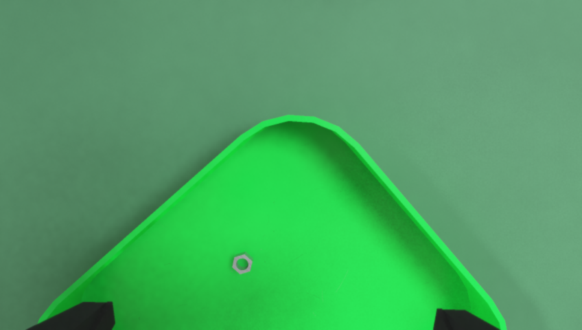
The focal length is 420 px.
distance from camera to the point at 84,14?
About 218 millimetres.
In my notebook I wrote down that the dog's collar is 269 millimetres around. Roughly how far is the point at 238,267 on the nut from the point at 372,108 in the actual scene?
About 109 millimetres.
